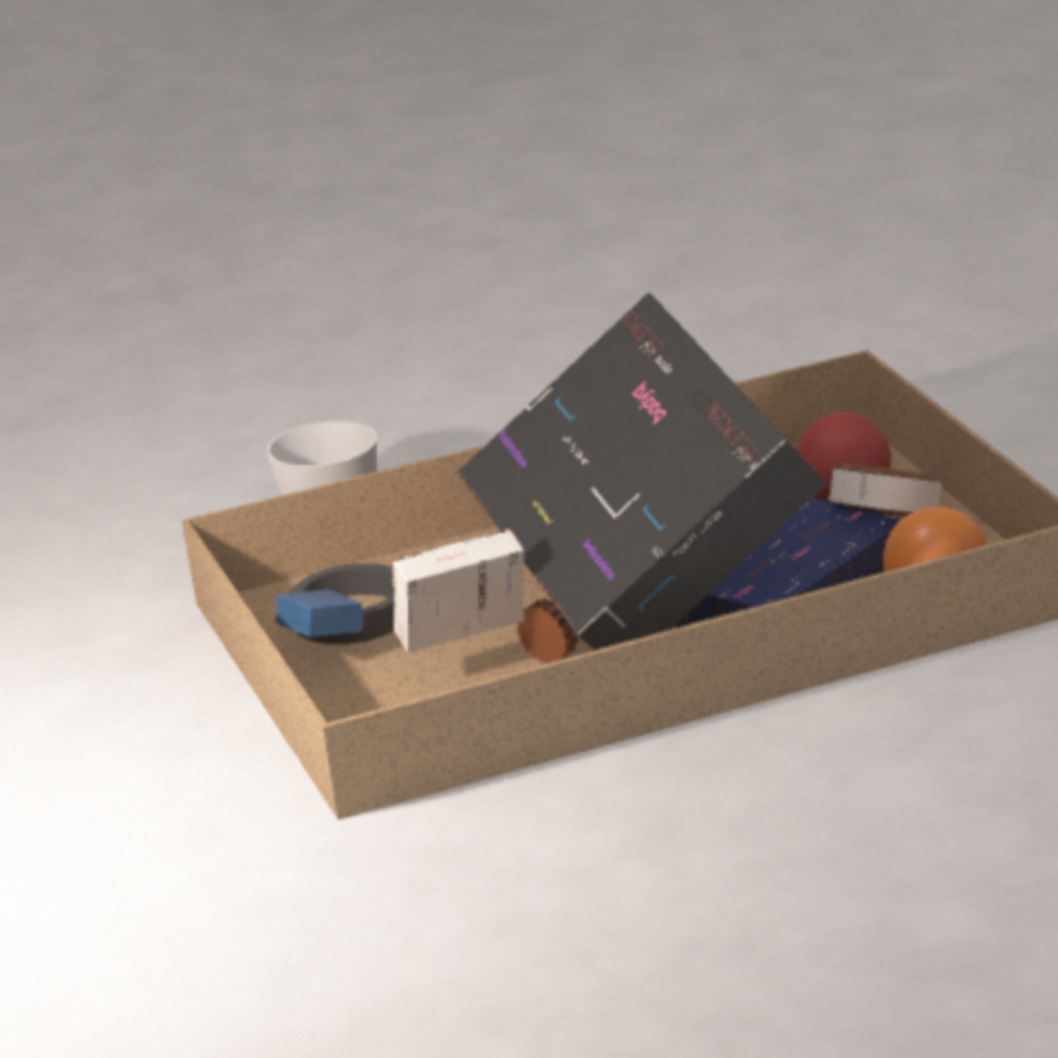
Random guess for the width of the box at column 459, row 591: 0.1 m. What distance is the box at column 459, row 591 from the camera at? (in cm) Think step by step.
Physical size ≈ 9.9 cm
Endpoints: (396, 608), (523, 573)
Size in pixels = √((523 − 396)² + (608 − 573)²) = 132 px
Focal length ≈ 3510 px
Distance from the camera = focal length × physical size / size in pixels = 3510 × 9.9 / 132 = 263.2 cm
